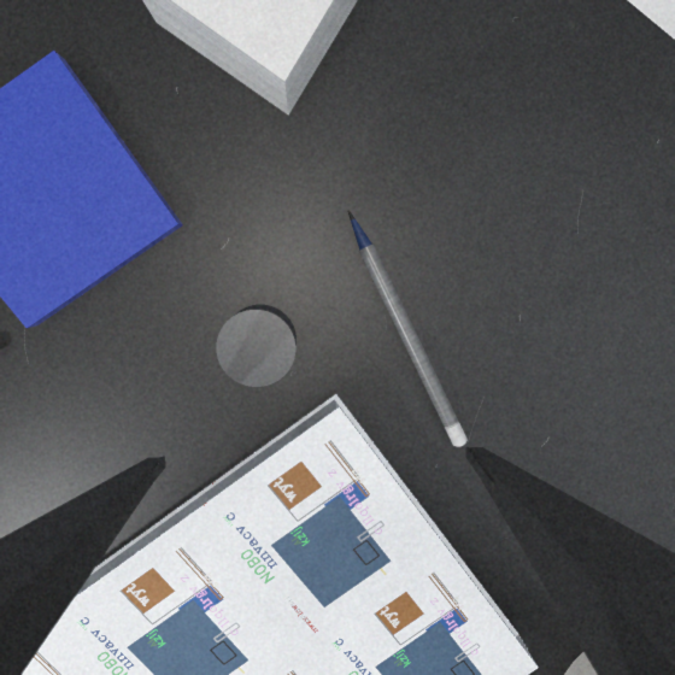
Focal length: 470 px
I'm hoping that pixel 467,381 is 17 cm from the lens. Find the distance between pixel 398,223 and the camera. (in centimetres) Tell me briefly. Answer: Roughly 20.1 cm.
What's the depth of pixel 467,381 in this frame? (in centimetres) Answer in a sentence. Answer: I'd say 21.5 cm.
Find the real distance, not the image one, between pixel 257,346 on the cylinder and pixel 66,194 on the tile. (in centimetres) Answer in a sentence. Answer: My estimate is 9.5 cm.
